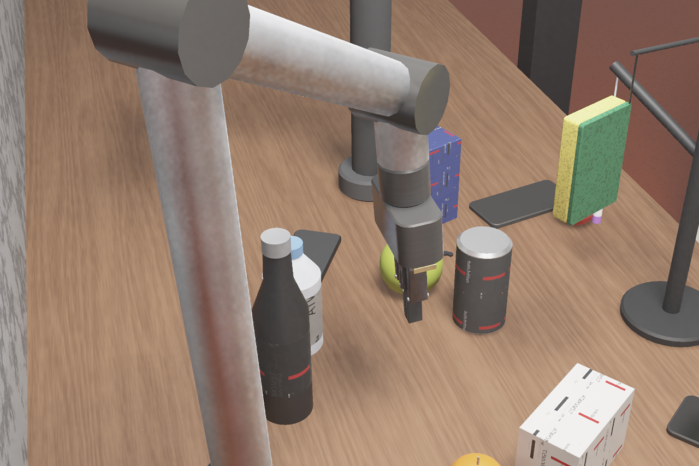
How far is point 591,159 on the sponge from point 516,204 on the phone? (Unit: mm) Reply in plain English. That's roughly 486 millimeters.
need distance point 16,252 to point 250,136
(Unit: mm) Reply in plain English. ~510 millimeters
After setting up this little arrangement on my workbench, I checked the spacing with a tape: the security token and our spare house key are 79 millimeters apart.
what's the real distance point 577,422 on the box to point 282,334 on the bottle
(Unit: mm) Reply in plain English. Just about 308 millimeters.
